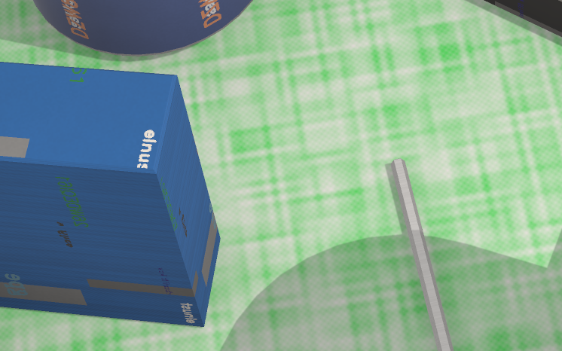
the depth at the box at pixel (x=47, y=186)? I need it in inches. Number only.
15.9
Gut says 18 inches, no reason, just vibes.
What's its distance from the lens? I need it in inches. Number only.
15.9
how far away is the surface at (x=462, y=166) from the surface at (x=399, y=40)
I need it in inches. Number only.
1.8
